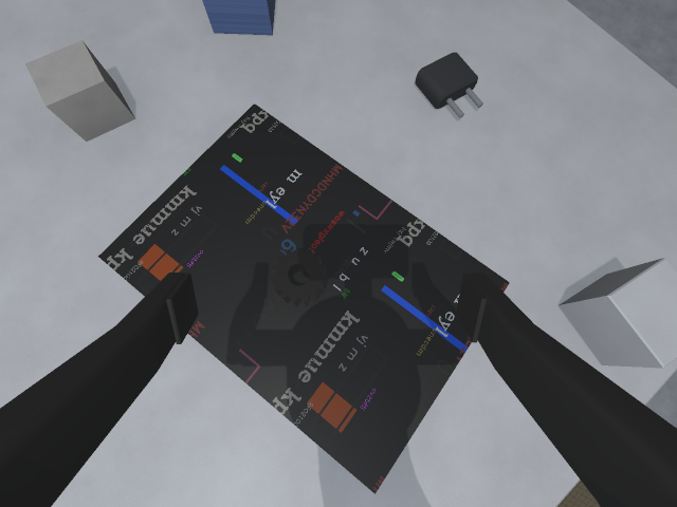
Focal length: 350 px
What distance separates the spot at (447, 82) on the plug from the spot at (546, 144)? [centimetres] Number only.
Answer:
9.3
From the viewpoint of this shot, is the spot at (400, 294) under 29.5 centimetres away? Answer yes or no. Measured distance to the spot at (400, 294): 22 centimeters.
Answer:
yes
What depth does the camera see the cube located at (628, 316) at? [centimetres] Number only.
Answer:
19.5
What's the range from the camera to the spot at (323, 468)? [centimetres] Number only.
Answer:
21
